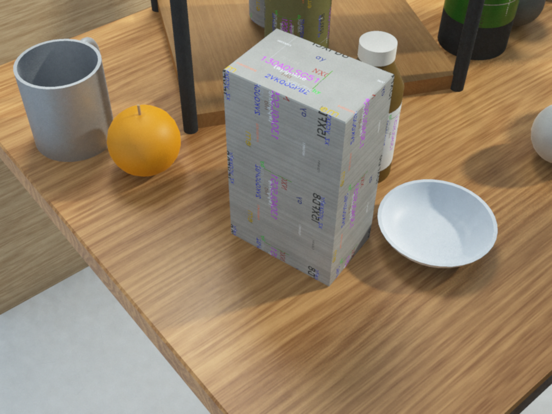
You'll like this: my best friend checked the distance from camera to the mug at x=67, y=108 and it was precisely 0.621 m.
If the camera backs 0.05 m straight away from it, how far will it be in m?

0.671

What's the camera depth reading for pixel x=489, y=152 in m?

0.678

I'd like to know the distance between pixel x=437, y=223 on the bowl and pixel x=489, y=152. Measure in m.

0.115

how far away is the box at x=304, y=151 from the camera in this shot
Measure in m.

0.486

